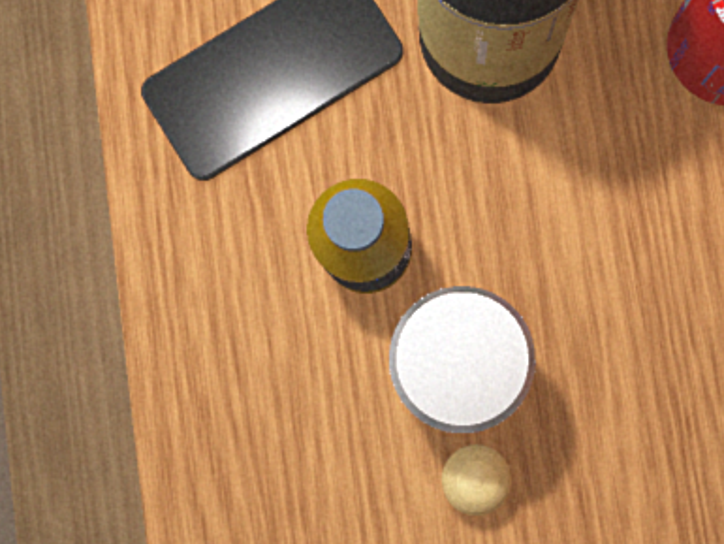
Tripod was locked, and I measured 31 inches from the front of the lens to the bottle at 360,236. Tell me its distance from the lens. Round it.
31 inches.
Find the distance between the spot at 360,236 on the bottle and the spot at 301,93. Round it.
8 inches.
